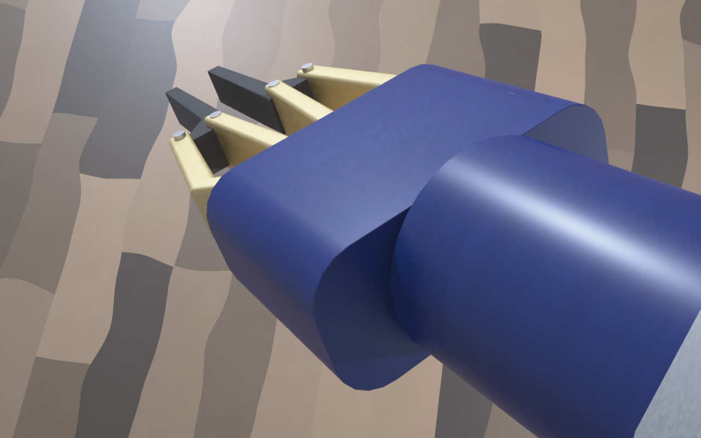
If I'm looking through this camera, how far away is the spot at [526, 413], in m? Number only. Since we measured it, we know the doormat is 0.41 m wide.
0.132

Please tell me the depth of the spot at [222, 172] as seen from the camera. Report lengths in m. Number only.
0.704

